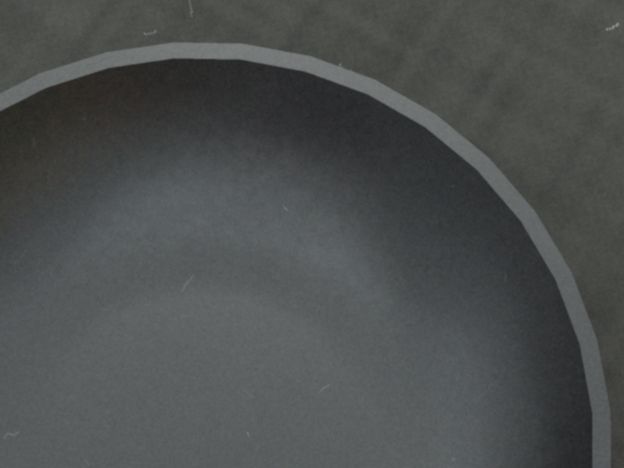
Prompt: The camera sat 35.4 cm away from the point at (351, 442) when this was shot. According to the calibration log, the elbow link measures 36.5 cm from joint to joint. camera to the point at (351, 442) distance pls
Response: 35.4 cm.

